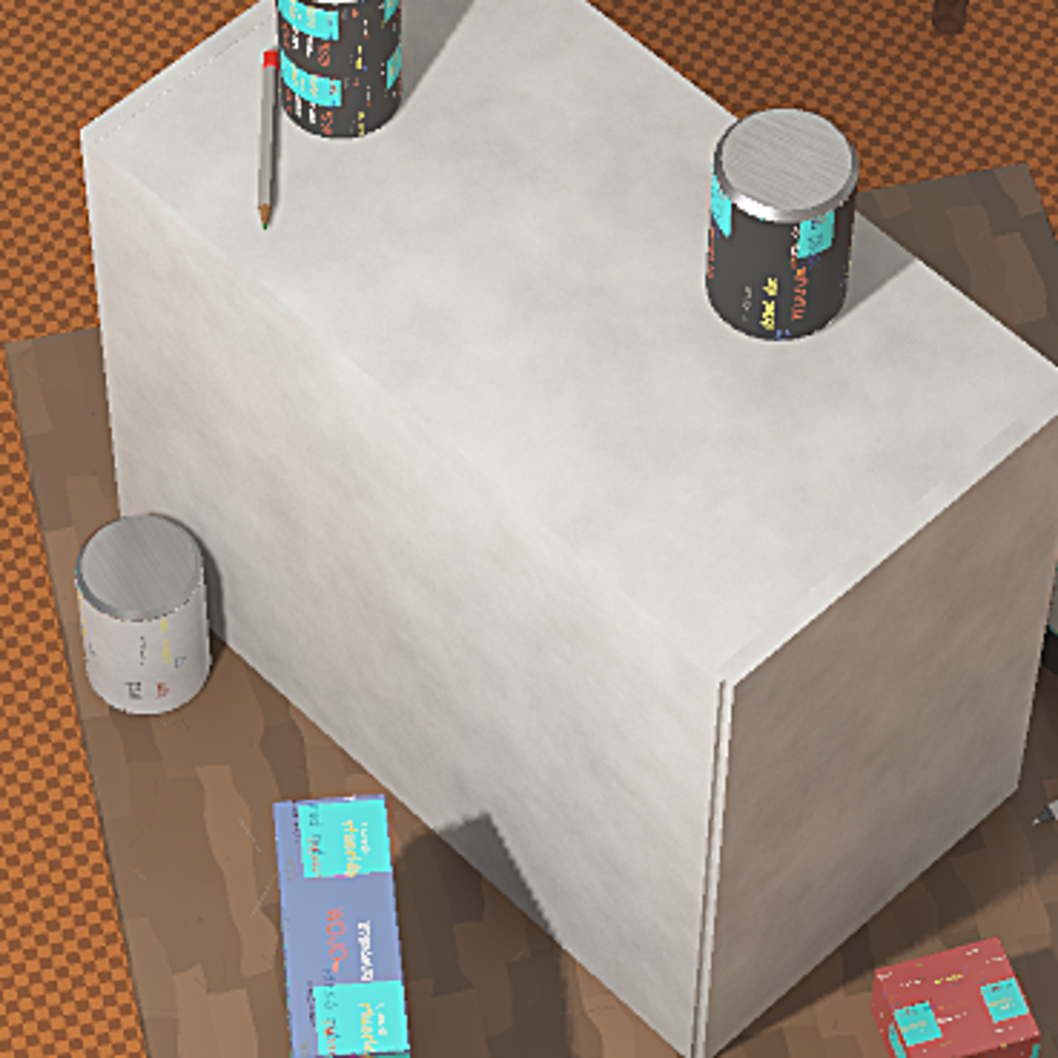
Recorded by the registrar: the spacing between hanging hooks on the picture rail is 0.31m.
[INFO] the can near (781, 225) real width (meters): 0.07
